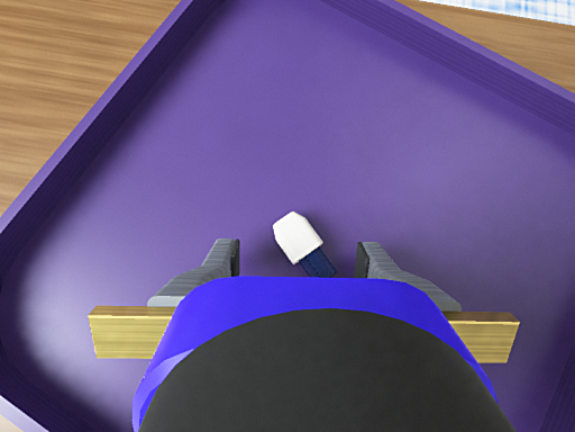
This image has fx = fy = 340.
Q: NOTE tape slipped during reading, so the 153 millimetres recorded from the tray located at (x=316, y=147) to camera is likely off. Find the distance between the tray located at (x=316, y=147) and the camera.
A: 188 millimetres.
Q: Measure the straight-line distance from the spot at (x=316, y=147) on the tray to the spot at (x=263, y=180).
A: 34 millimetres.
